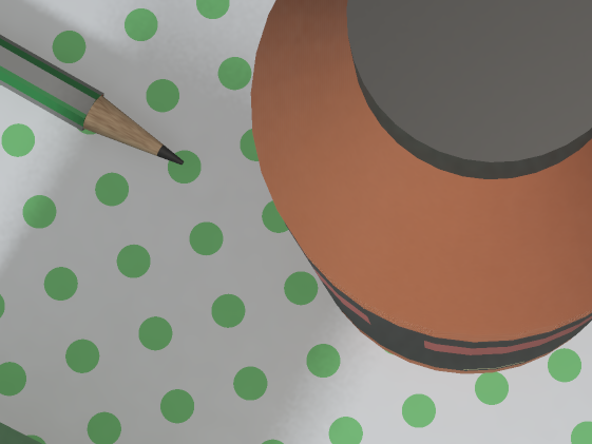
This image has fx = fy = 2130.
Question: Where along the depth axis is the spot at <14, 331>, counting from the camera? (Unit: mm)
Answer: 385

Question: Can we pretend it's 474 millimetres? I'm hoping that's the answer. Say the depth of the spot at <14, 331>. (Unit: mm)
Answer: 385

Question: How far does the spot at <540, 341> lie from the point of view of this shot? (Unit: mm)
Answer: 297

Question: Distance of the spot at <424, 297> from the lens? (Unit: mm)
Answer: 257

